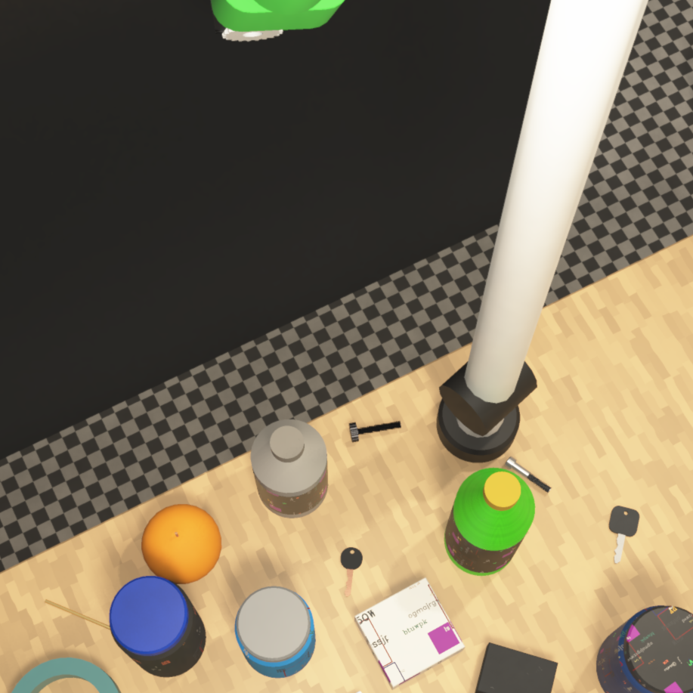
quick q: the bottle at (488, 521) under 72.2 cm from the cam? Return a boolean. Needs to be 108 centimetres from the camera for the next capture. False
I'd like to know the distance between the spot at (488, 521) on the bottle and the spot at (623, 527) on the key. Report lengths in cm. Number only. 21.5
